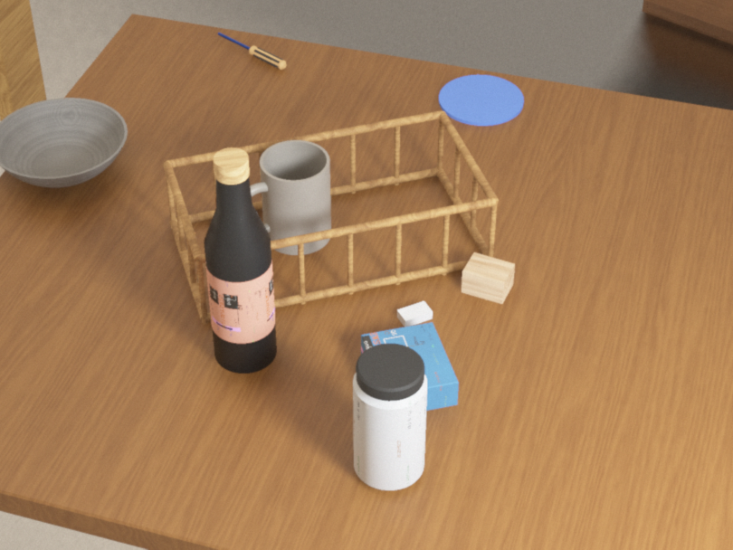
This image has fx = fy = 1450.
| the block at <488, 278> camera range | 1.42 m |
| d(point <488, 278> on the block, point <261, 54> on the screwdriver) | 0.5 m |
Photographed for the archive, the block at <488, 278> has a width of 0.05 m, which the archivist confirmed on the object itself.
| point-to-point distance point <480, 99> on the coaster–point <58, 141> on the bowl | 0.48 m |
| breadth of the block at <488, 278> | 0.05 m |
